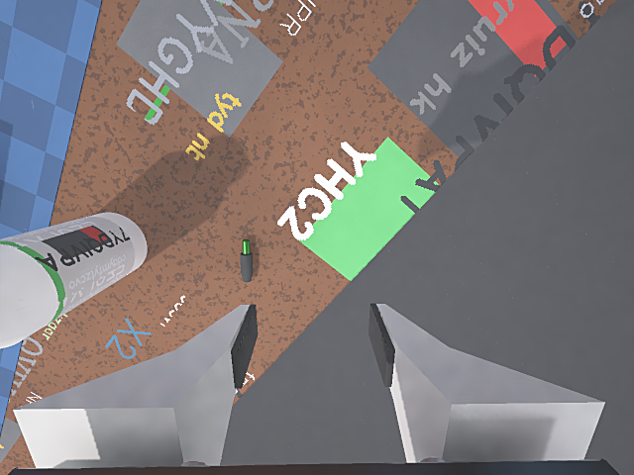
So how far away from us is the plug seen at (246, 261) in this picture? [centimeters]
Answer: 20.7 centimeters
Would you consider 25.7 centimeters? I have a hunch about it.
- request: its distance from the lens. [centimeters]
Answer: 20.7 centimeters
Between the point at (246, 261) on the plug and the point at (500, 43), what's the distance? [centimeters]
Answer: 22.1 centimeters
